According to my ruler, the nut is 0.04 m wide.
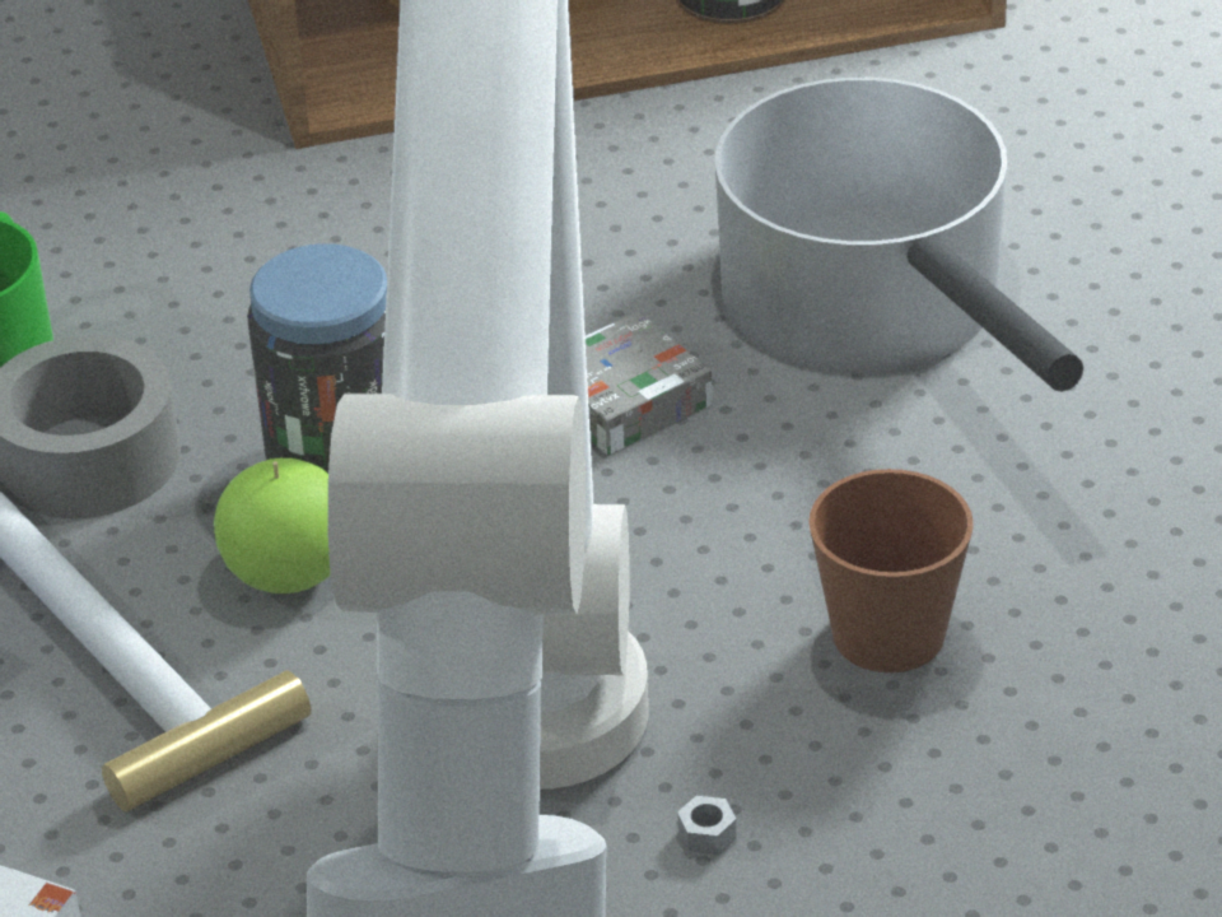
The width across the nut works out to 0.04 m.
